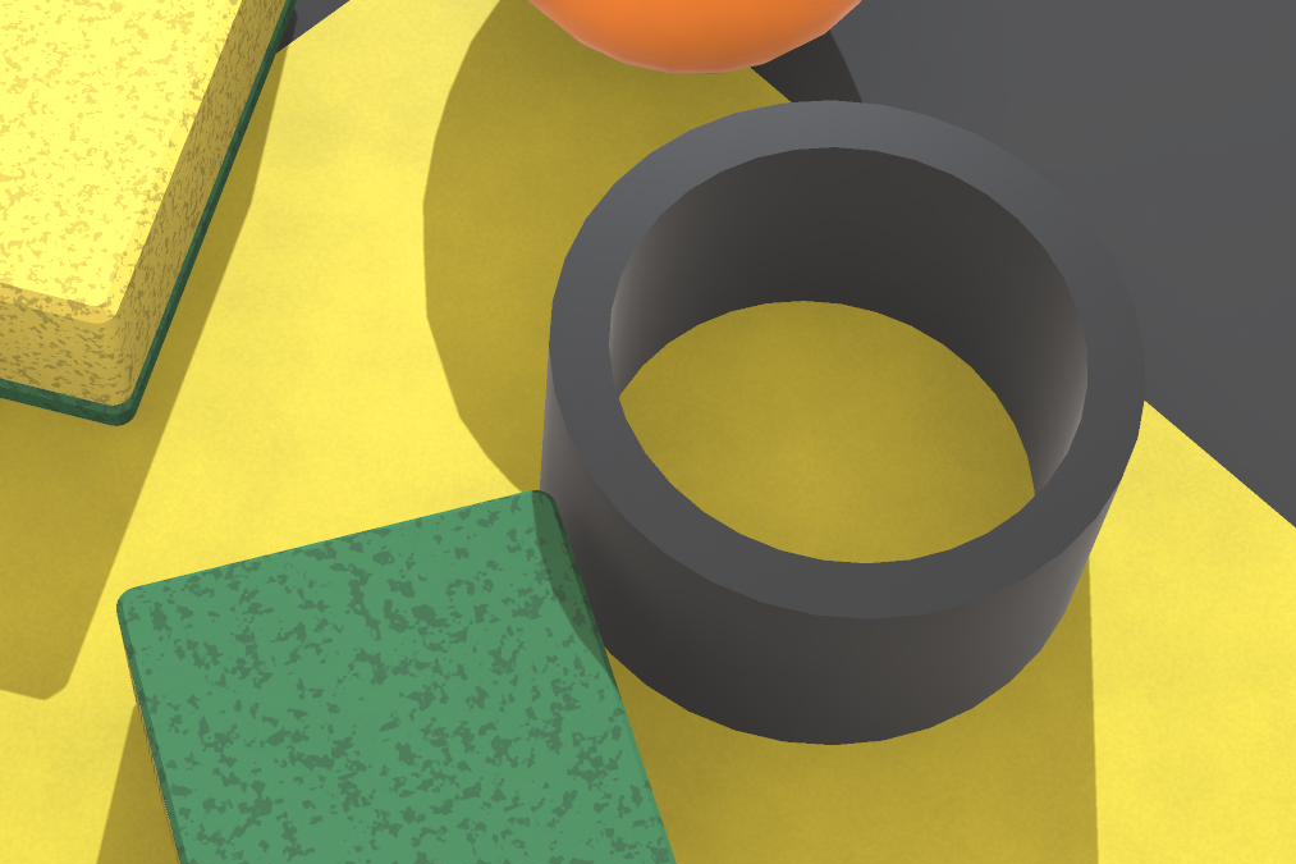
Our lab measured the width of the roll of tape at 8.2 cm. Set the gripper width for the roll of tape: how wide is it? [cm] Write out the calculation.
Actual span = 8.2 cm (as stated)
No estimate is needed, so the answer is 8.2 cm.
